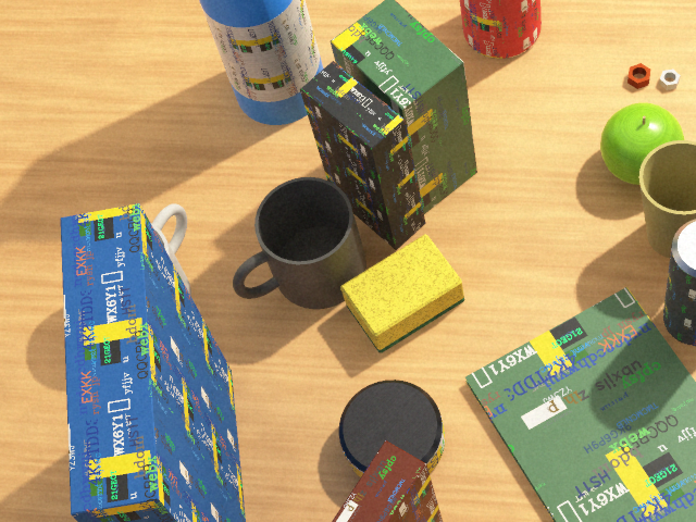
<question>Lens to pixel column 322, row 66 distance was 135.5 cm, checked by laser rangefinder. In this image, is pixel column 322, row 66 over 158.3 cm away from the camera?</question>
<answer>No</answer>
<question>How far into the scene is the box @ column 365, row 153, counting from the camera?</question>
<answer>The depth is 114.6 cm.</answer>
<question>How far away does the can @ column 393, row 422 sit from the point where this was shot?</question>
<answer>That's 116.9 cm.</answer>
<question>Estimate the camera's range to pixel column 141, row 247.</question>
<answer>The camera is 97 cm from pixel column 141, row 247.</answer>
